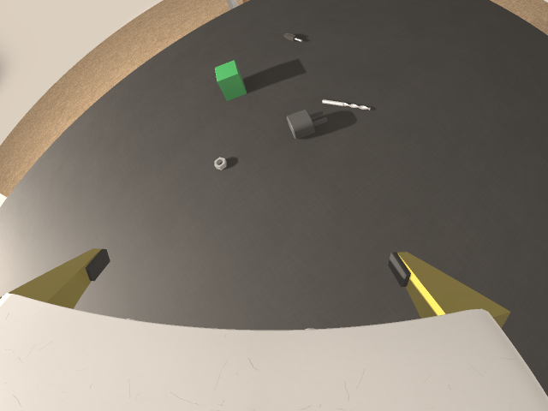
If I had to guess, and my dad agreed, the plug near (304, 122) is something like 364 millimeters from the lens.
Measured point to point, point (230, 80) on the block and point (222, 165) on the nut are 123 millimeters apart.
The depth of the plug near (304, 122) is 297 millimeters.
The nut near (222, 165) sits 318 millimeters from the camera.
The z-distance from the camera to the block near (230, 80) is 345 millimeters.
